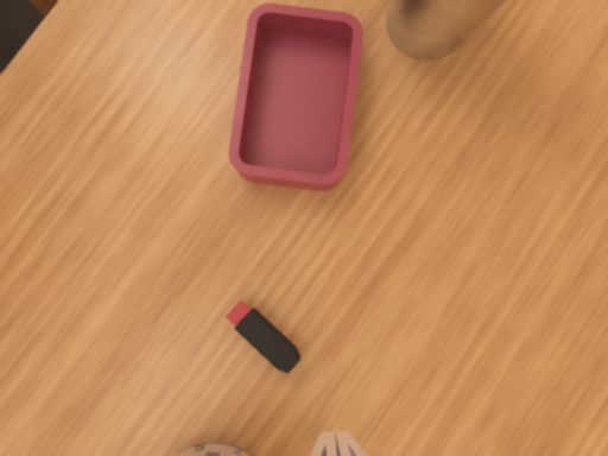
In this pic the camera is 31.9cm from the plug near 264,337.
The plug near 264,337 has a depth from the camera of 31.9cm.
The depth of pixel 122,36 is 35.3cm.
